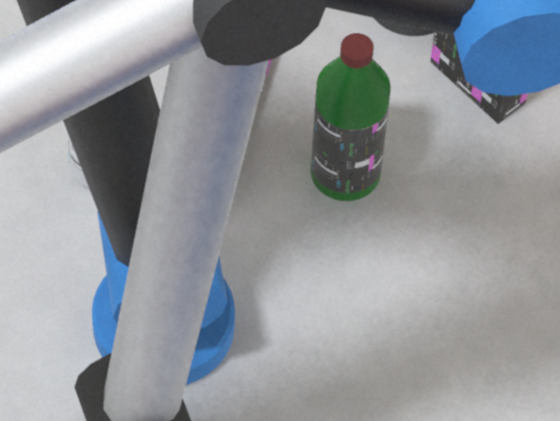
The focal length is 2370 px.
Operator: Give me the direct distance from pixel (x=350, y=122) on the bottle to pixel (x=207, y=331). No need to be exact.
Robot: Roughly 23 centimeters in a straight line.
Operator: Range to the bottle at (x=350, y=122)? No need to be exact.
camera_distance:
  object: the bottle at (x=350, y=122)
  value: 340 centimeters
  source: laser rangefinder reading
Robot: No need to estimate: it's 340 centimeters.
